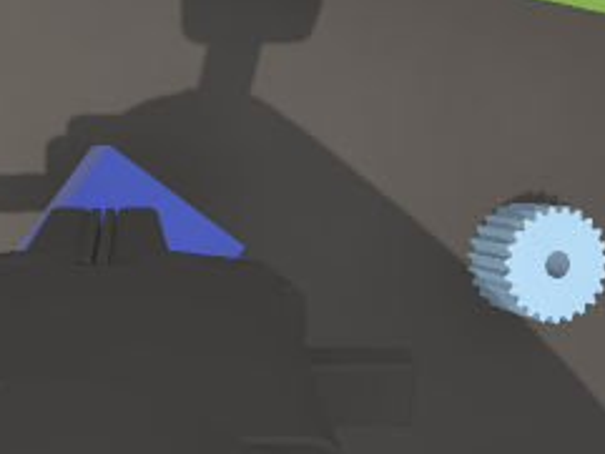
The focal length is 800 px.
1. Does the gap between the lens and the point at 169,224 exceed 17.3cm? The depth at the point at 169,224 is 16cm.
No.
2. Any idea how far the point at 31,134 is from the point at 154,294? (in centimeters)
I get 11.7cm.
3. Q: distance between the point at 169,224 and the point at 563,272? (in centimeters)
I get 10.8cm.
